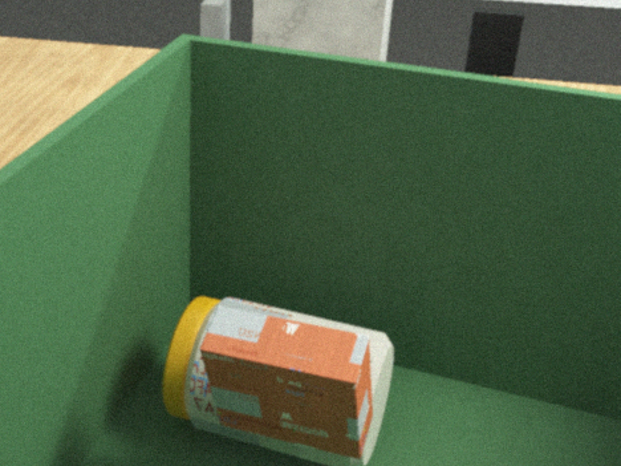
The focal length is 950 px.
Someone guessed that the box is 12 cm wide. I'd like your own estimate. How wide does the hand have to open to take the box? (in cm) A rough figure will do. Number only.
9

